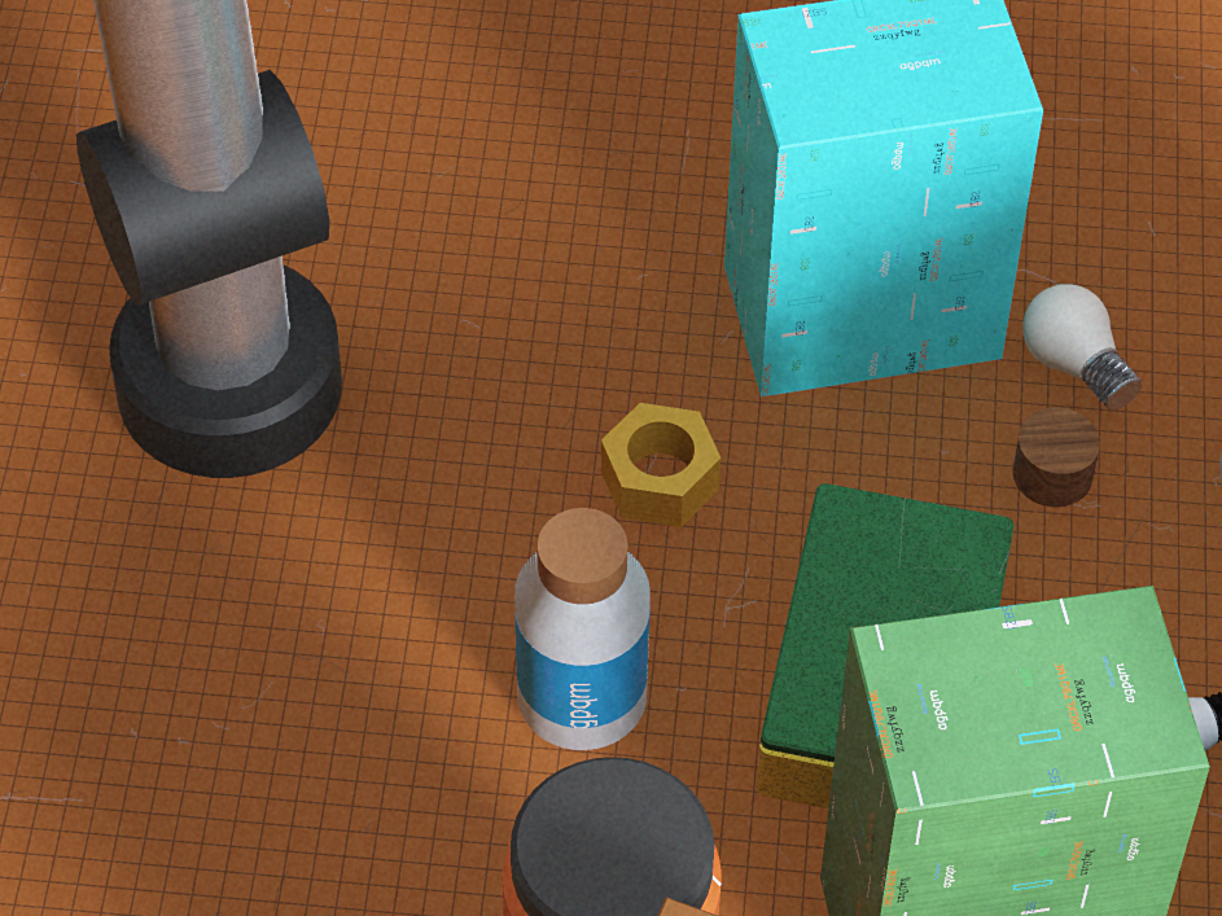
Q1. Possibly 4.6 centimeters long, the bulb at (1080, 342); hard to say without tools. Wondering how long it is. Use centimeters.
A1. 5.2 centimeters

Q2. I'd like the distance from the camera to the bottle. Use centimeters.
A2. 114.5 centimeters

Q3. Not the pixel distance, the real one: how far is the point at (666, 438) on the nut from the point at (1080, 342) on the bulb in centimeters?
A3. 15.8 centimeters

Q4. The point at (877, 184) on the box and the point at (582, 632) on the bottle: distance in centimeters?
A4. 19.3 centimeters

